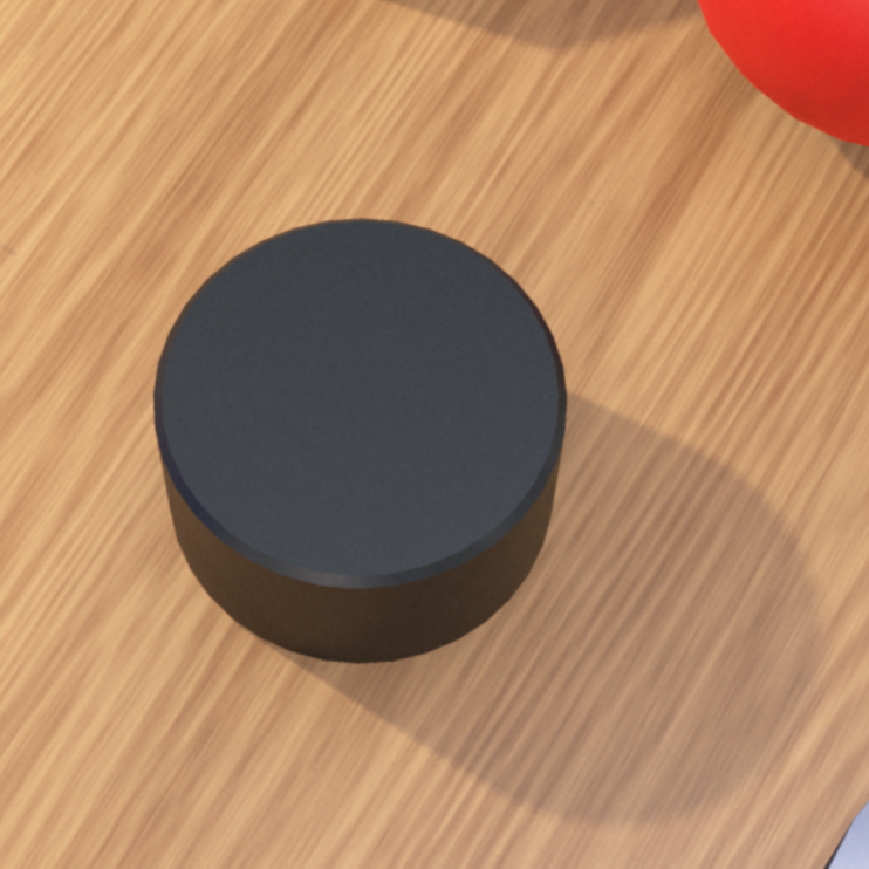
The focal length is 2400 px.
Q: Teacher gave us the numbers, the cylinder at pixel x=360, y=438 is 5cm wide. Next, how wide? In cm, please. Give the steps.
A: Real size ~ 5.0 cm (given)
Answer: 5.0 cm
